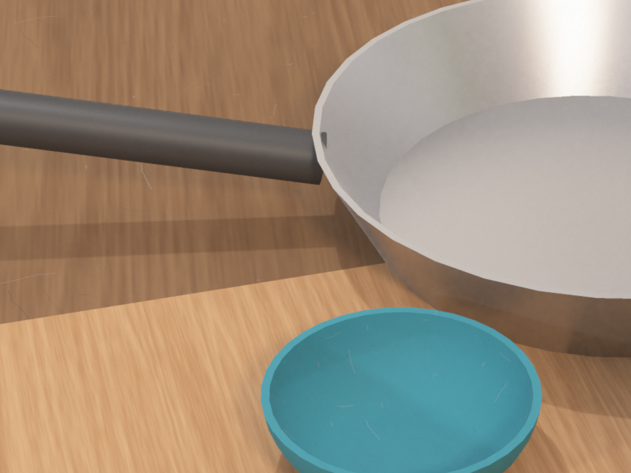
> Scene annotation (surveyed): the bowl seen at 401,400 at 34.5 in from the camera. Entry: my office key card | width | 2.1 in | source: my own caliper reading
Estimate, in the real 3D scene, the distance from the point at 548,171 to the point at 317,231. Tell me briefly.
Straight line: 4.9 in.
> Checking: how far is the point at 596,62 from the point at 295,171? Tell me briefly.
Straight line: 8.2 in.
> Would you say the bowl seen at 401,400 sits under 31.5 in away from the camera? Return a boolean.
false
